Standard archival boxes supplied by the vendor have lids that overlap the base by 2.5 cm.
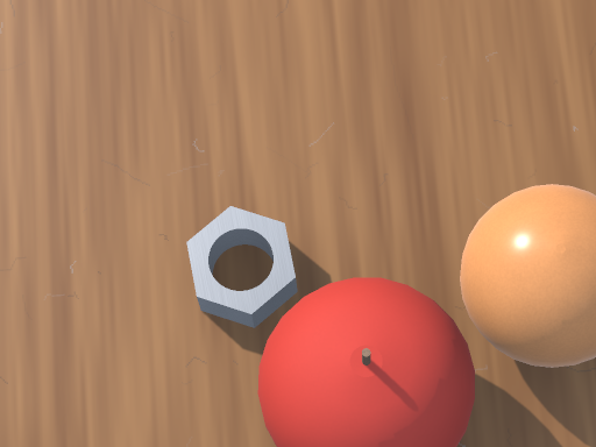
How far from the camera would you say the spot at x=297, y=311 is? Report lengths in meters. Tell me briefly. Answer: That's 0.559 meters.
